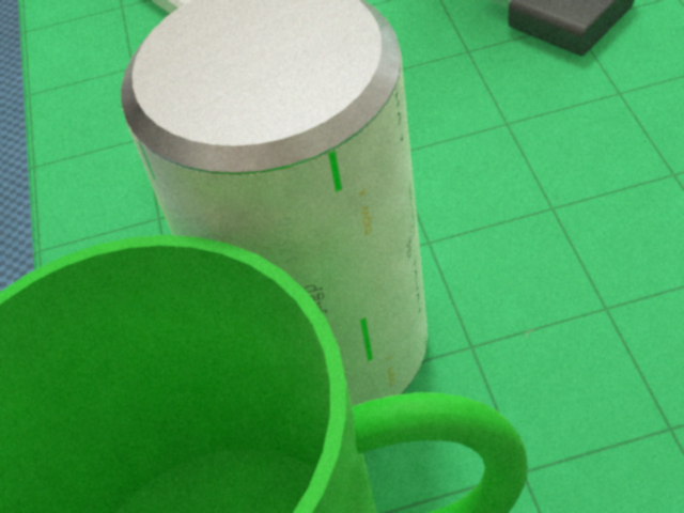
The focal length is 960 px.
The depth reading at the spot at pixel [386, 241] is 241 millimetres.
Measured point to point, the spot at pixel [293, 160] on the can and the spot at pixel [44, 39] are 277 millimetres apart.
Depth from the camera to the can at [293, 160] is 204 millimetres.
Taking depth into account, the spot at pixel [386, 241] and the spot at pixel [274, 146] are 50 millimetres apart.
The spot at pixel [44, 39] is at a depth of 438 millimetres.
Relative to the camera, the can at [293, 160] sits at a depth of 204 millimetres.
